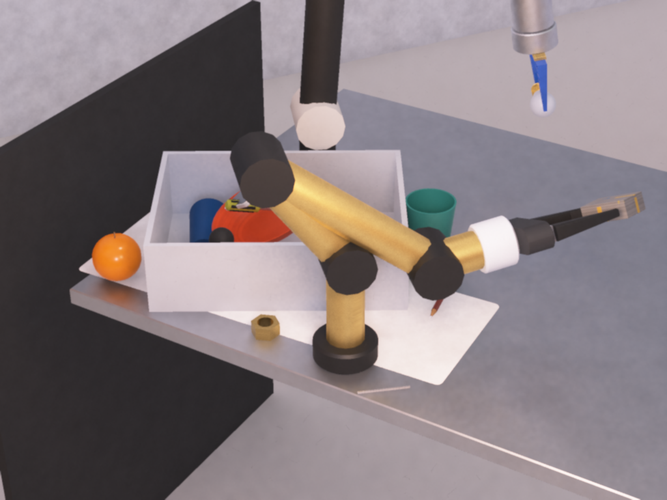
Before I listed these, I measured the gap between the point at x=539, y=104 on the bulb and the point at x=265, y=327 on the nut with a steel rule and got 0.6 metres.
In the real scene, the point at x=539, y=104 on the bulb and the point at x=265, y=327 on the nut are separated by 0.6 metres, point to point.
